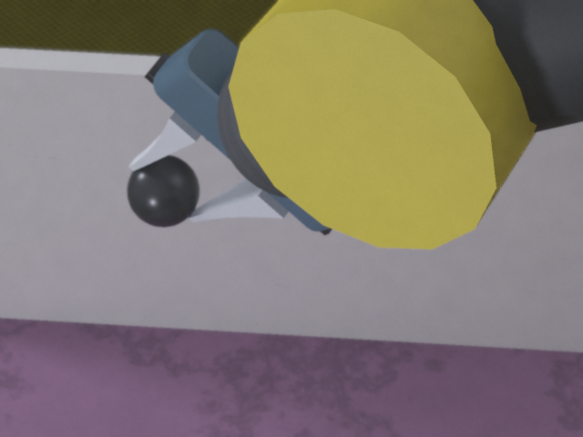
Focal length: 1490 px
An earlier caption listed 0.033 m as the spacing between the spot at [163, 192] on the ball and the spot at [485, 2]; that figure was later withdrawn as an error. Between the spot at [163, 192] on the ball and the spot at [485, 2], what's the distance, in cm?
About 32.1 cm.
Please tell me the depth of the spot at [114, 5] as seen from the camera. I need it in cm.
It's 269.2 cm away.
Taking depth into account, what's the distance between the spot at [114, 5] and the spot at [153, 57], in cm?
I get 172.9 cm.
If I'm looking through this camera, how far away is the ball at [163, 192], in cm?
Roughly 79.2 cm from the viewpoint.
